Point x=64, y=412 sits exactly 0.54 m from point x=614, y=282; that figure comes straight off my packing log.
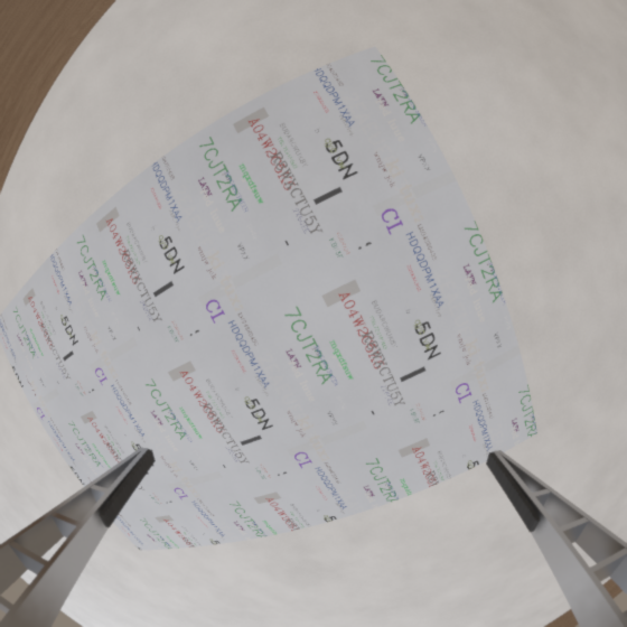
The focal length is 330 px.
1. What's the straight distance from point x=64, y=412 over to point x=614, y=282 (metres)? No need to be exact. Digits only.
0.54
